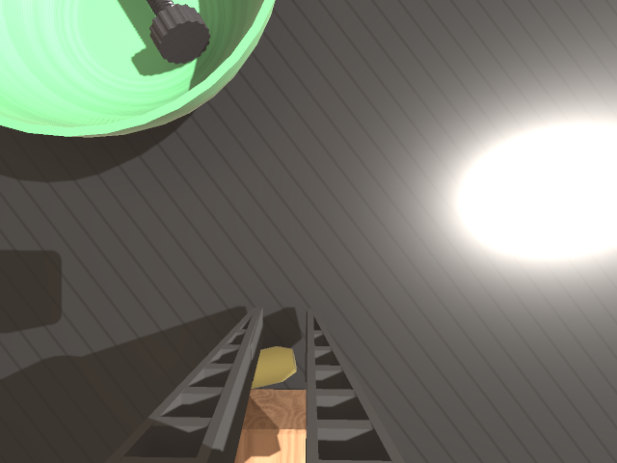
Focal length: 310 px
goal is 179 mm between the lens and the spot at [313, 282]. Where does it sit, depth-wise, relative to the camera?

154 mm

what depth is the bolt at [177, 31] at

128 mm

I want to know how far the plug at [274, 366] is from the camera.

138 mm

